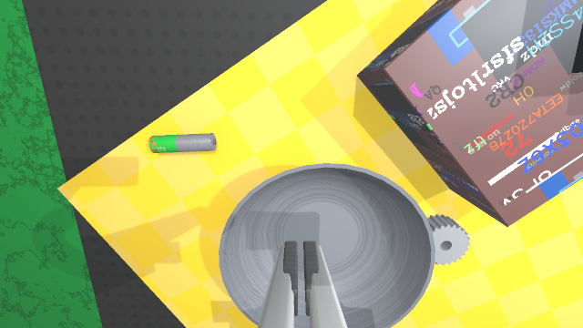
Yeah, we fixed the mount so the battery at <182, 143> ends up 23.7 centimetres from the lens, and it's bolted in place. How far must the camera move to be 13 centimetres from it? 10.7 centimetres
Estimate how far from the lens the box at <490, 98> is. 16.1 centimetres
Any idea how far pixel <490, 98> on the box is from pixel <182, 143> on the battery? 24.5 centimetres
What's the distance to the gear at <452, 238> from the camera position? 25.2 centimetres
